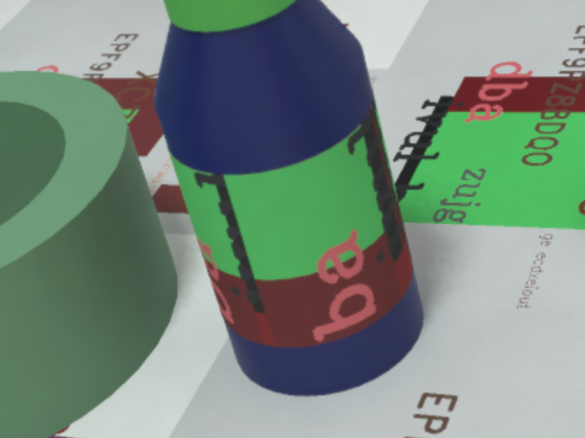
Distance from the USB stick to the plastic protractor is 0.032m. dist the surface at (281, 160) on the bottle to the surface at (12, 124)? 0.119m
